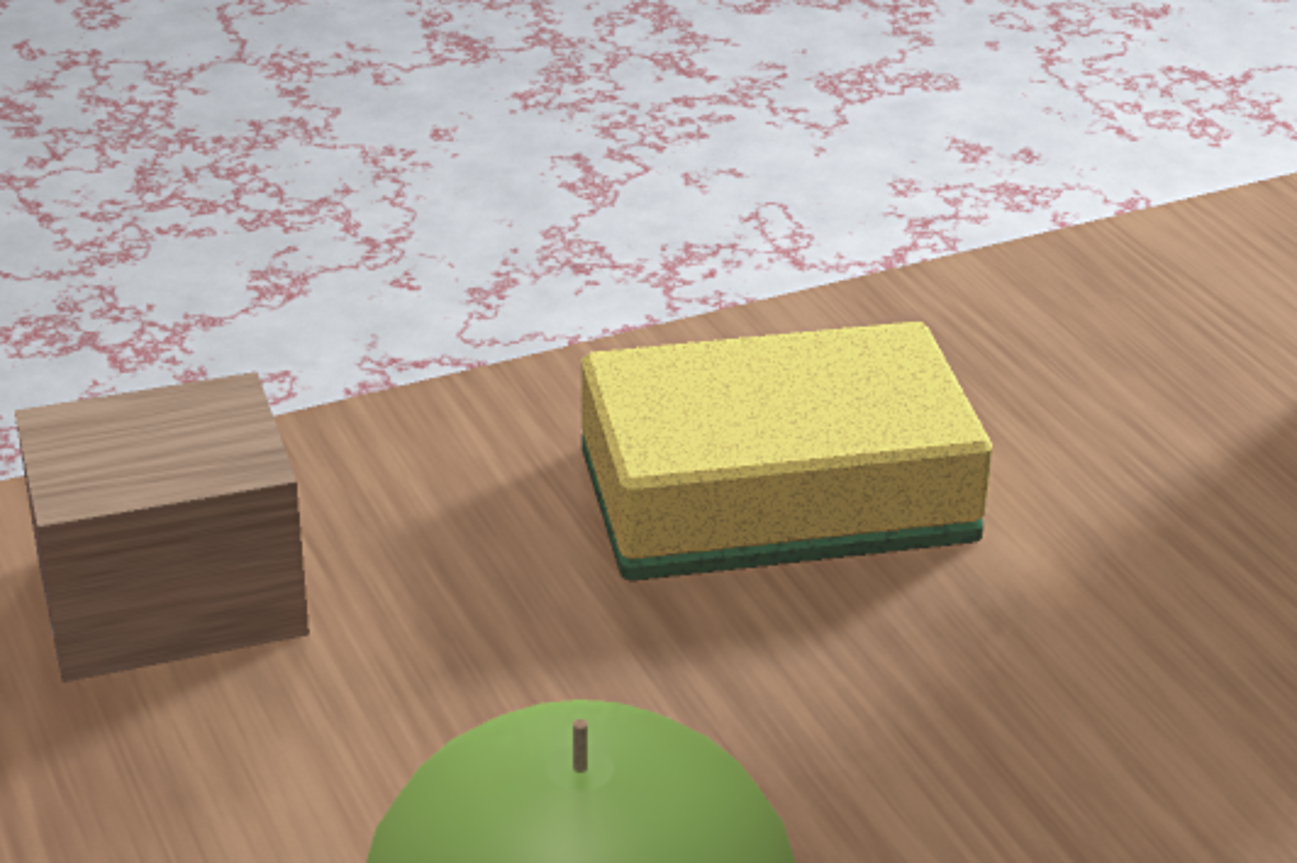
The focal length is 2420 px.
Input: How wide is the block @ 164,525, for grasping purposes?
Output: 5.7 cm
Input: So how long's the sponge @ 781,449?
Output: 9.9 cm
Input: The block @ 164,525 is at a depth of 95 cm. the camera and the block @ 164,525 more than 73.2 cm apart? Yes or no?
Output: Yes
